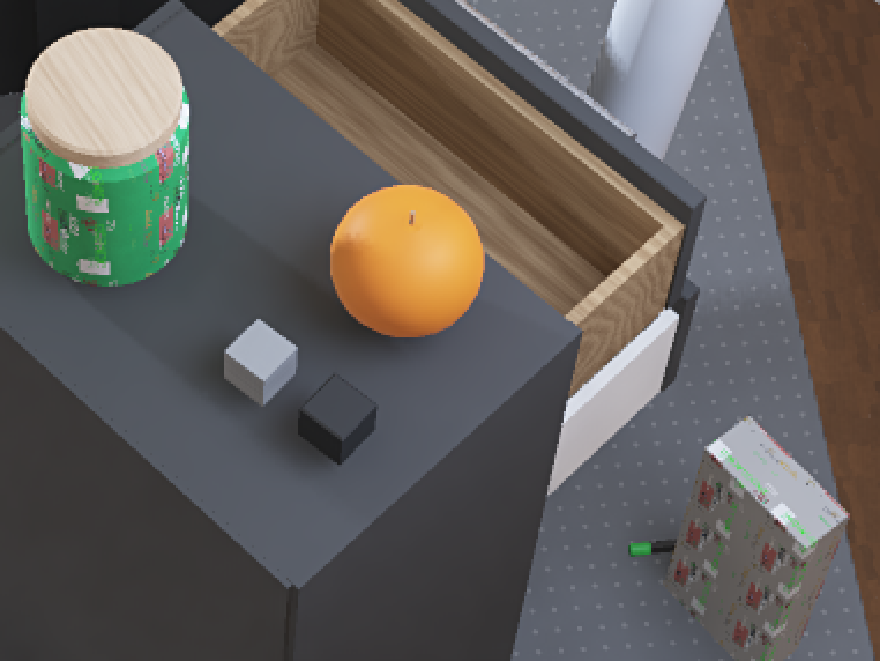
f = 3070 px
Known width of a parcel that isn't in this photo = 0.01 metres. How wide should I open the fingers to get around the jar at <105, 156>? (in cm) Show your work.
Distance from the camera ≈ 155.1 cm
Opposite edges: (24, 157), (188, 157)
Apparent span = 188 - 24 = 164 px
True span = distance from the camera * apparent span / focal length = 155.1 * 164 / 3070 = 8.3 cm
